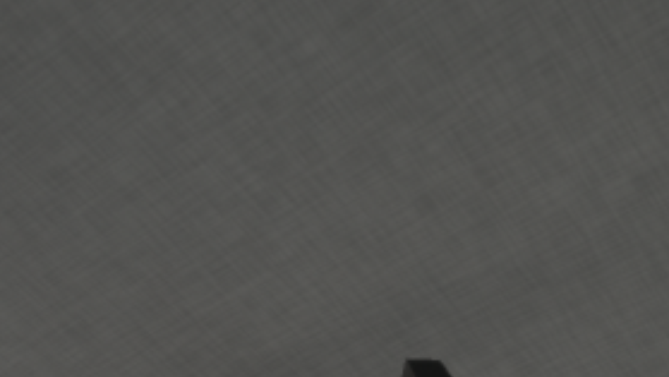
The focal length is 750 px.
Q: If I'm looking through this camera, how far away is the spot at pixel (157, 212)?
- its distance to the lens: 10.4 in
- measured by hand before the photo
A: 10.4 in
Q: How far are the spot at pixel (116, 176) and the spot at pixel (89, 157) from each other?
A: Approximately 0.5 in
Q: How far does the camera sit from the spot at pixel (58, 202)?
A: Approximately 10.1 in
